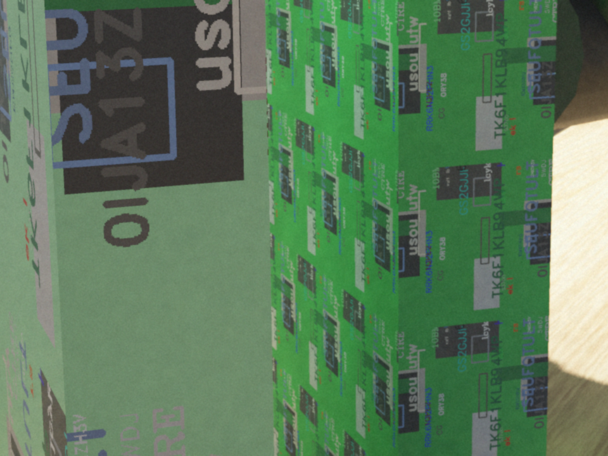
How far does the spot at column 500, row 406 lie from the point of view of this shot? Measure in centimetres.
About 53 cm
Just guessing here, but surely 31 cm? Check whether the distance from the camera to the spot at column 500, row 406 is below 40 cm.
No
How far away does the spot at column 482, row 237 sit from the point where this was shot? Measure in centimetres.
About 51 cm
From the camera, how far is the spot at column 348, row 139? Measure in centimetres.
About 54 cm
